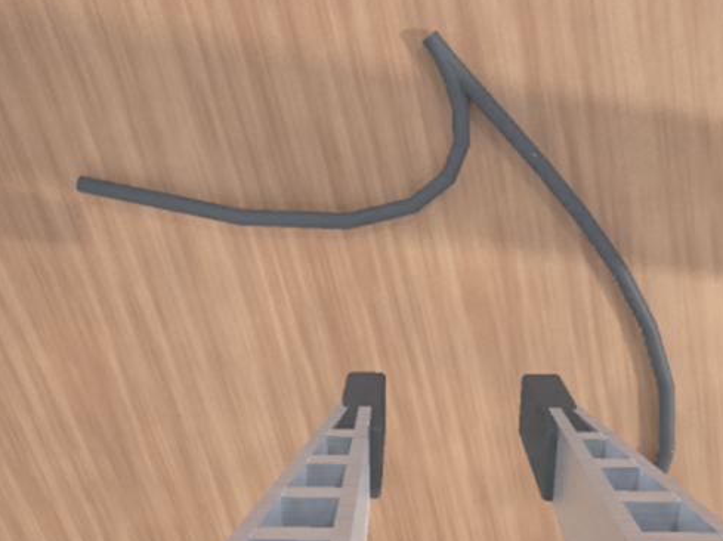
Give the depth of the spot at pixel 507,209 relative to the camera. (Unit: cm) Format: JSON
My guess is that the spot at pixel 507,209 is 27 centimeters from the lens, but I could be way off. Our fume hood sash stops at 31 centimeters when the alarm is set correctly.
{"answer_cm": 20.7}

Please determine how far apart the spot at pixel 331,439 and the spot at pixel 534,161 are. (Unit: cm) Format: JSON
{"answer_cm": 12.9}

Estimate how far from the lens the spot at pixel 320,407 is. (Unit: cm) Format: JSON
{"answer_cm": 23.6}

